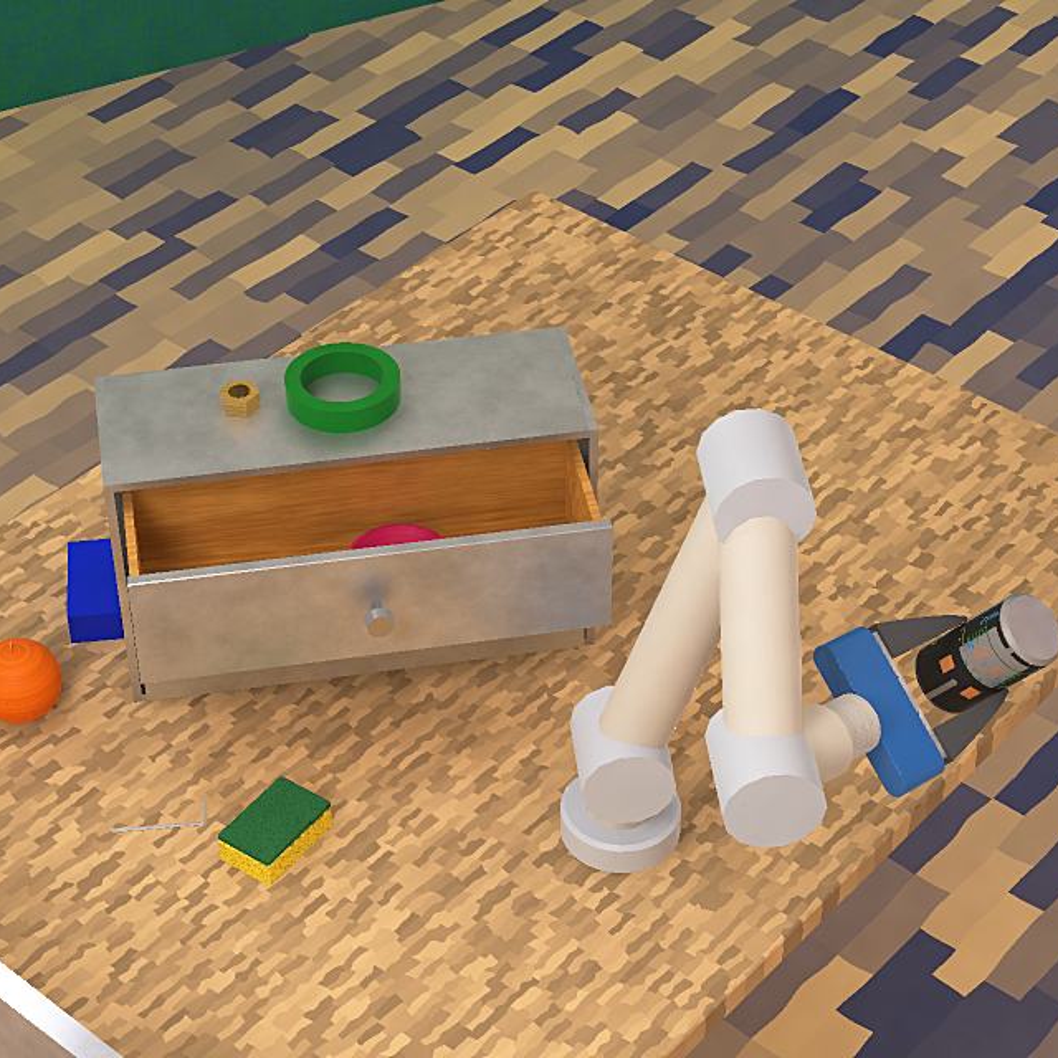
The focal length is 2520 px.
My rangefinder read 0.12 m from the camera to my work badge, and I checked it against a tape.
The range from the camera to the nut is 2.27 m.
